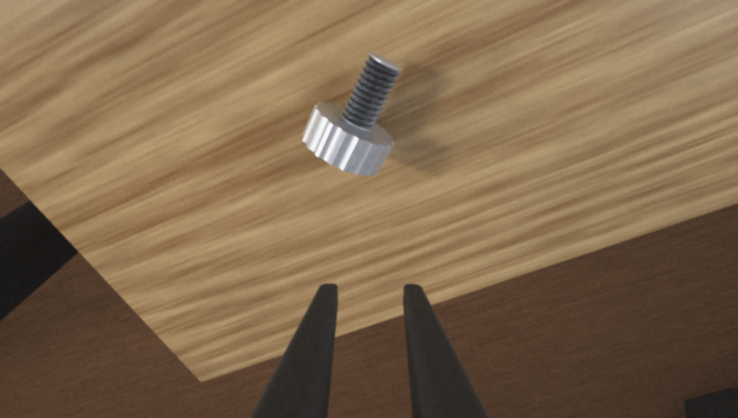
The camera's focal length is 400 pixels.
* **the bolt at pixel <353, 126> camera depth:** 0.212m
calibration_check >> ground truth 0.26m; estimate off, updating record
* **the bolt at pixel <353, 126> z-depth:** 0.26m
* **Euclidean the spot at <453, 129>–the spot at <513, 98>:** 0.047m
